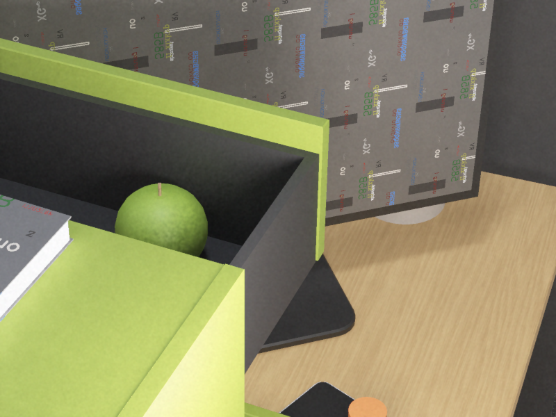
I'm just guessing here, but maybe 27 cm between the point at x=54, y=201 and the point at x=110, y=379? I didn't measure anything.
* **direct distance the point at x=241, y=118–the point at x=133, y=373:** 29 cm.
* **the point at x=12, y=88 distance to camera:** 108 cm.
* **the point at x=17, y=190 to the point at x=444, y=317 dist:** 50 cm.
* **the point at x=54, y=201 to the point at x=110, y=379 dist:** 36 cm.
